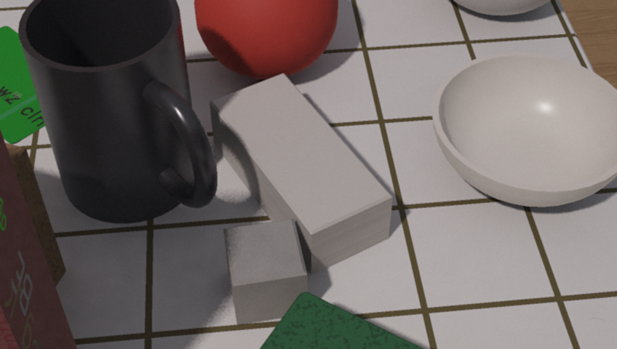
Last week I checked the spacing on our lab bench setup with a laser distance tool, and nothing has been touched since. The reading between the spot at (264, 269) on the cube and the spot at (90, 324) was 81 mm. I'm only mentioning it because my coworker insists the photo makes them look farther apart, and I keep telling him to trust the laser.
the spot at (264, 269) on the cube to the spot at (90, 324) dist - 81 mm
